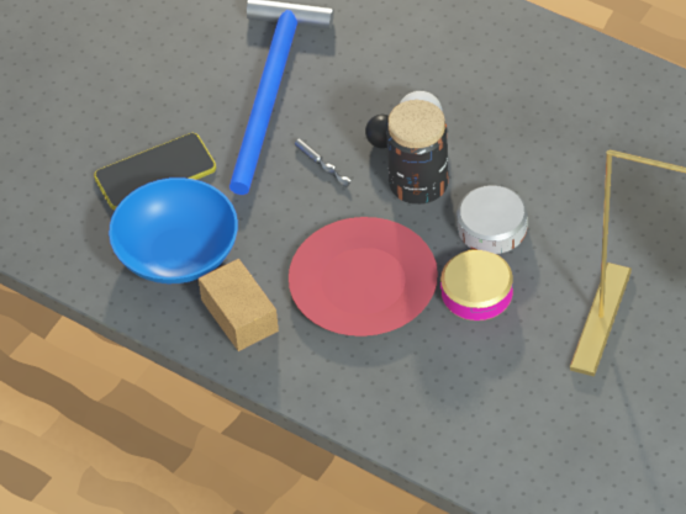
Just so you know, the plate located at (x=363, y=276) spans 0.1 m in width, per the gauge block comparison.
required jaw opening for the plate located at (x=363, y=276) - 0.1 m
